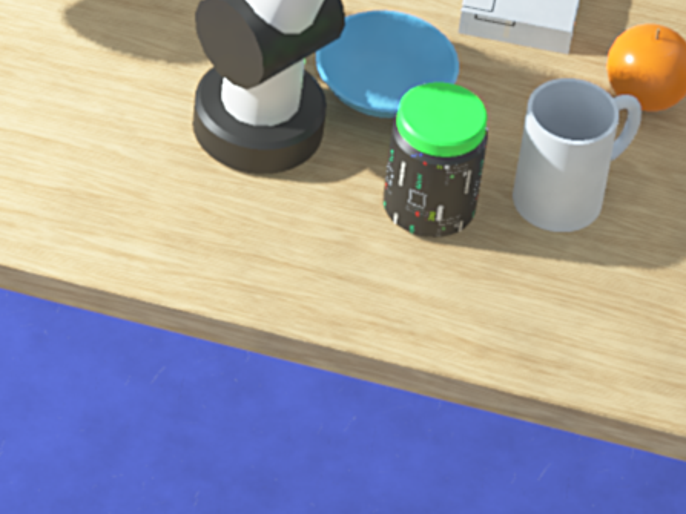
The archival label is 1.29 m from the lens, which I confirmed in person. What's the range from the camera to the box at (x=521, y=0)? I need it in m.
4.01 m
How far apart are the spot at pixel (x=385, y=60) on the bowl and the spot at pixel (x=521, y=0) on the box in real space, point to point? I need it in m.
0.12 m
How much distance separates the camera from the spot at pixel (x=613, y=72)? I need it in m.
3.95 m
